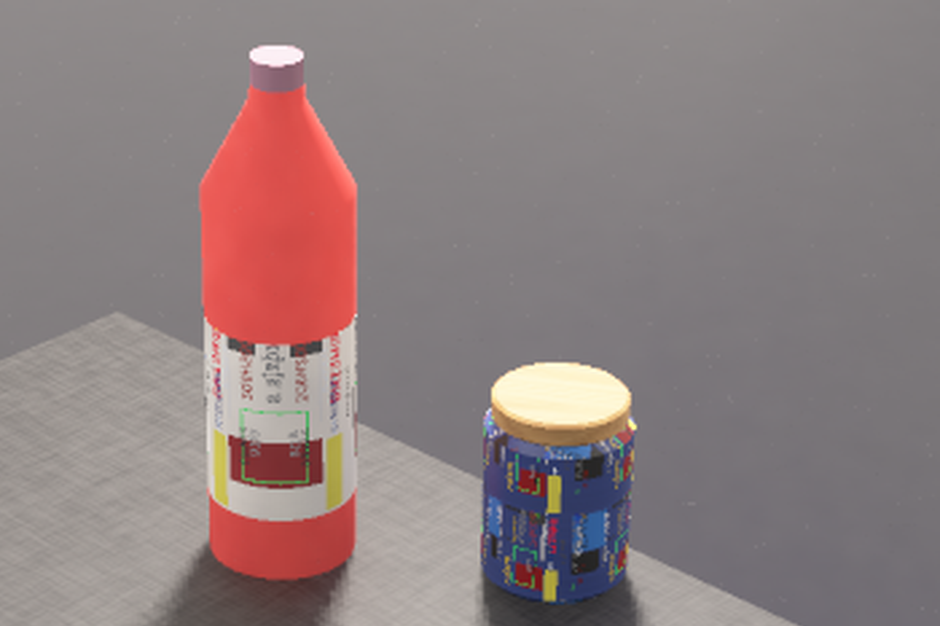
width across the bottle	0.09m
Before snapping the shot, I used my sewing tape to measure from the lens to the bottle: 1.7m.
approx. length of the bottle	0.32m
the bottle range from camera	1.7m
